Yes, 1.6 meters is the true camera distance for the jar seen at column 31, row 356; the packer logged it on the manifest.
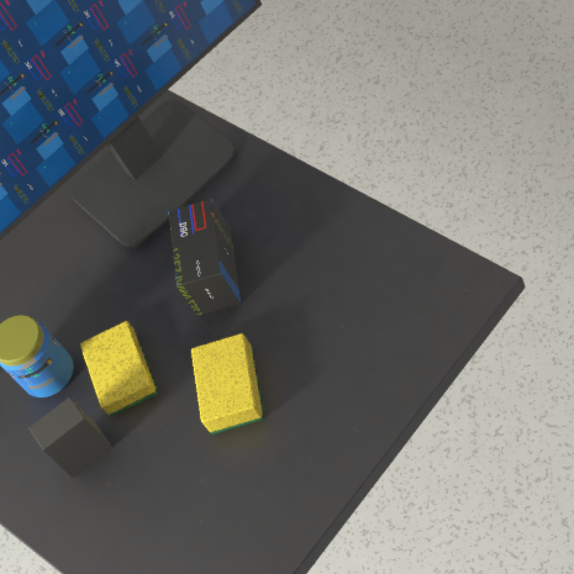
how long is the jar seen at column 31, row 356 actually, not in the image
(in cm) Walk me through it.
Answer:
Depth ≈ 160.0 cm, as given
Edge pixels: (0, 324), (63, 386)
Apparent size = sqrt((63 - 0)^2 + (386 - 324)^2) = 88 px
Focal length ≈ 1480 px
Physical size = depth * apparent size / focal length = 160.0 * 88 / 1480 = 9.5 cm
